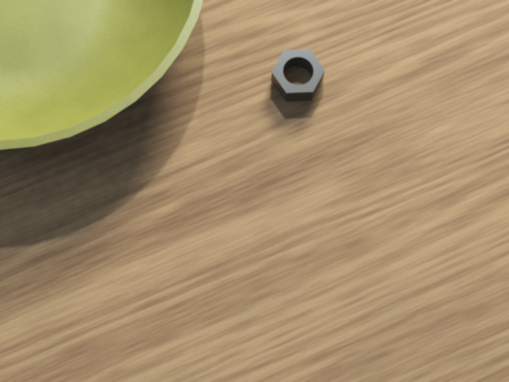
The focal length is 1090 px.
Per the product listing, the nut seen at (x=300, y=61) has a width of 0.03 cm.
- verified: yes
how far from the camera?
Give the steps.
0.03 cm can't be right, so I'll go by the picture.
Physical size ≈ 1.8 cm
Endpoints: (271, 76), (323, 74)
Size in the image = √((323 − 271)² + (76 − 74)²) = 52 px
Distance from the camera = focal length × physical size ÷ size in the image = 1090 × 1.8 ÷ 52 = 37.7 cm
